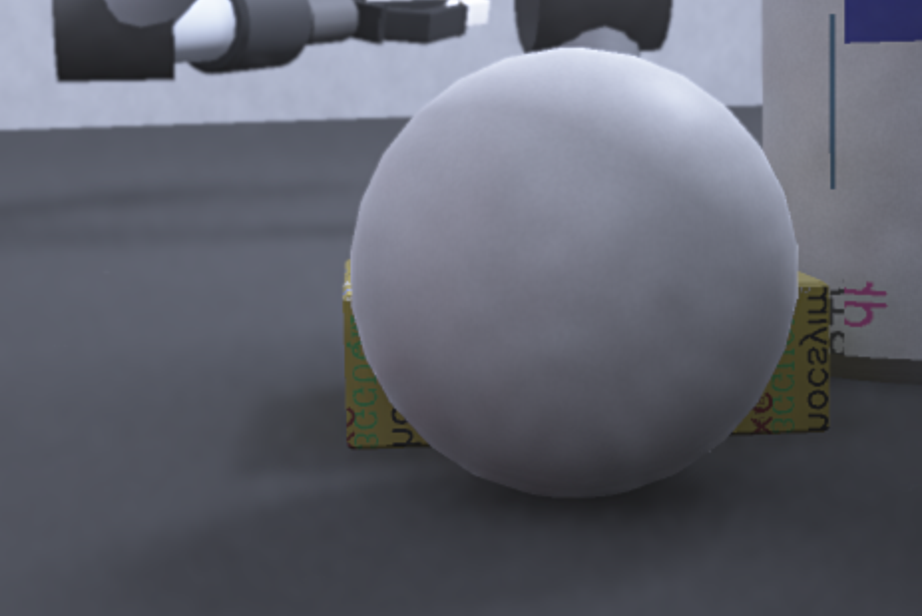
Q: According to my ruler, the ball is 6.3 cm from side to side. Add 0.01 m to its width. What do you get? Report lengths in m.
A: 0.073 m
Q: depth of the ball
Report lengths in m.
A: around 0.235 m
